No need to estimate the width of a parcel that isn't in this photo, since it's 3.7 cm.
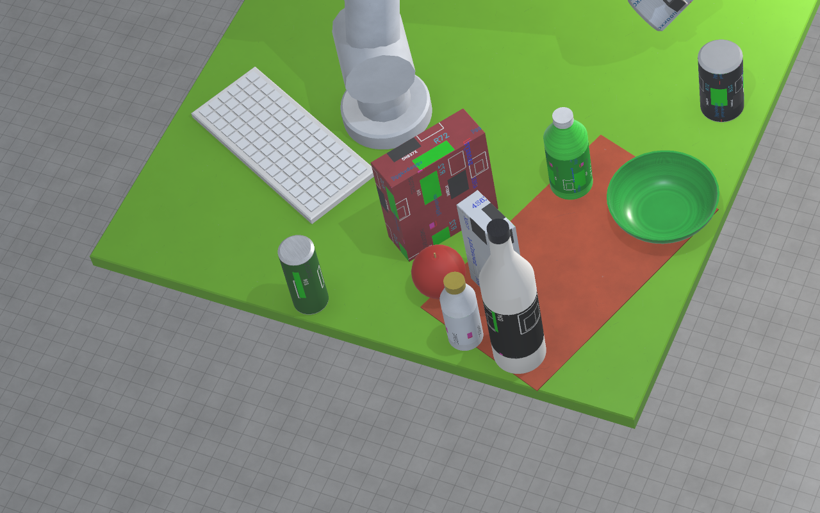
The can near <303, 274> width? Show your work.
Depth ~ 330.4 cm
Opposite edges: (285, 280), (320, 269)
Size in pixels = sqrt((320 - 285)**2 + (280 - 269)**2) = 37 px
Focal length ~ 2300 px
Actual size = depth * size in pixels / focal length = 330.4 * 37 / 2300 = 5.3 cm
